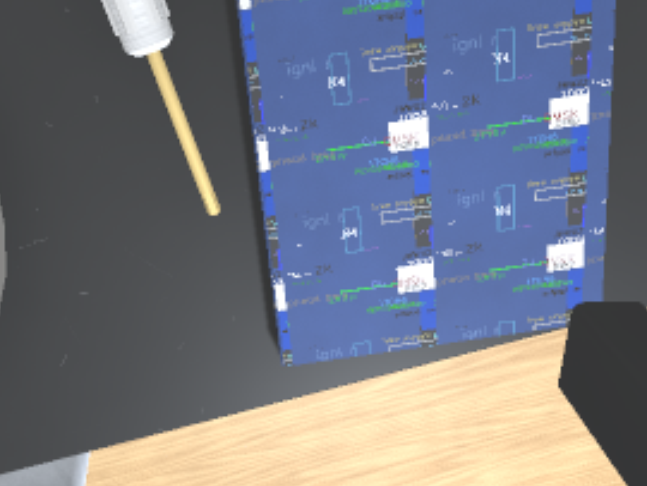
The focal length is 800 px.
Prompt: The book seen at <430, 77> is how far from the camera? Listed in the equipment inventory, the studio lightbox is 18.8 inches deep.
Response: approx. 13.2 inches

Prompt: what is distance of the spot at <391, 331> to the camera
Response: approx. 15.1 inches

